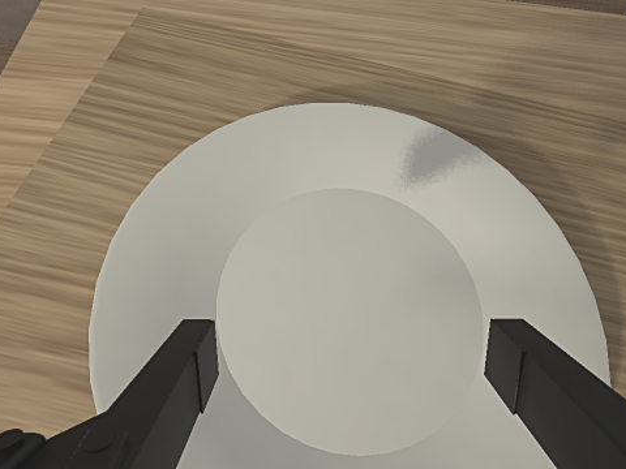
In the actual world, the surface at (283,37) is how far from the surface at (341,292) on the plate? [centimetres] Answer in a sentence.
A string stretched from the surface at (341,292) on the plate to the surface at (283,37) would measure 20.4 cm.
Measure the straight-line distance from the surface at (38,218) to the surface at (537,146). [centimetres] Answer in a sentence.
The segment joining the surface at (38,218) and the surface at (537,146) has a length of 31.4 cm.
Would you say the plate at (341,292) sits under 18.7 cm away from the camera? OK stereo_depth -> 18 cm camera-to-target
yep
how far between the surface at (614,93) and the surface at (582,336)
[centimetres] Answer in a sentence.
The distance from the surface at (614,93) to the surface at (582,336) is 20.4 cm.
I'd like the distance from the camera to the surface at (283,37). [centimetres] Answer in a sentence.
Relative to the camera, the surface at (283,37) sits at a depth of 26.1 cm.
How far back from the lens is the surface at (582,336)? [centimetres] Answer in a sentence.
The z-distance from the camera to the surface at (582,336) is 17 cm.
